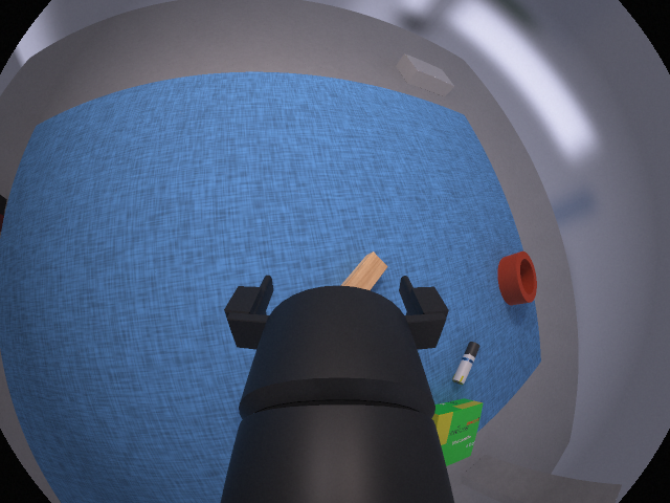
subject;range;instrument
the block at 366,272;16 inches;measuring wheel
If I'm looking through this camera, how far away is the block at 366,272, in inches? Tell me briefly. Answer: From what you told me, 16 inches.
